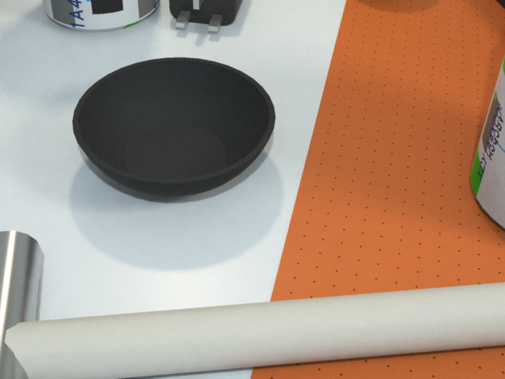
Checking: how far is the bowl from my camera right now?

42.2 centimeters

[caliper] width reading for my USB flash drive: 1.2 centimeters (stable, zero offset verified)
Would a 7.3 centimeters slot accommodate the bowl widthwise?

no

